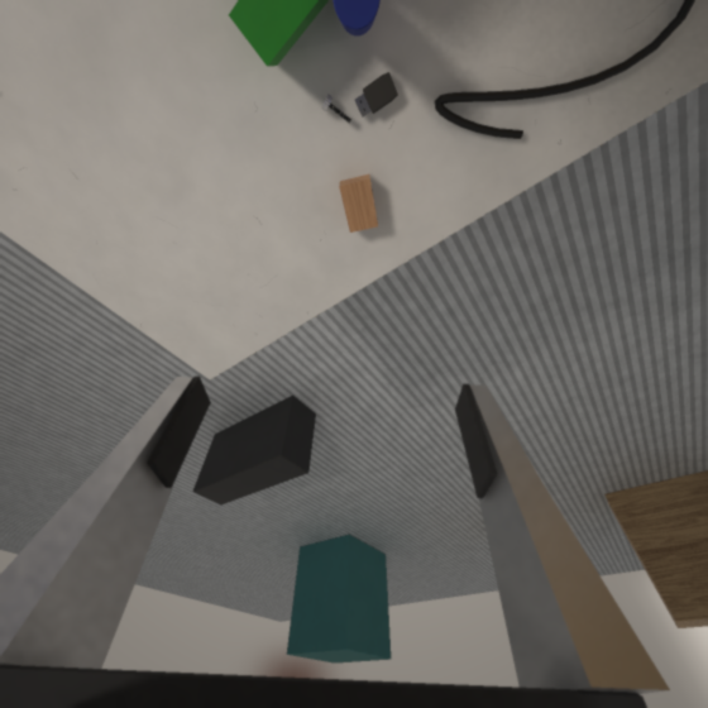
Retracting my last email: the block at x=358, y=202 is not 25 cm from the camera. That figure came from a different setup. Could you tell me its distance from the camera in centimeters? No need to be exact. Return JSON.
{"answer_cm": 32}
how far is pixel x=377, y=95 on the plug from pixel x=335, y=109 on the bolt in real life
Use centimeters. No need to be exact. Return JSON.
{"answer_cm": 4}
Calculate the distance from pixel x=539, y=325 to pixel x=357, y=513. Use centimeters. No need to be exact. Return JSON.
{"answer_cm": 180}
